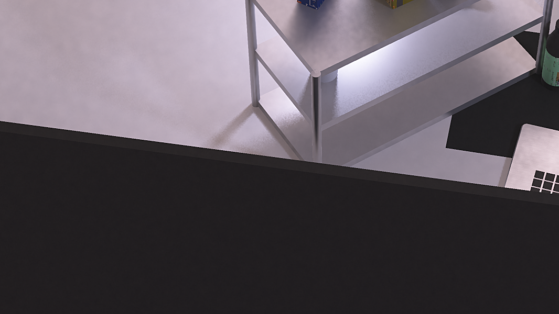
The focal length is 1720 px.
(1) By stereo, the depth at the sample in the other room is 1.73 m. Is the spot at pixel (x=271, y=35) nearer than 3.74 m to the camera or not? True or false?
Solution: True
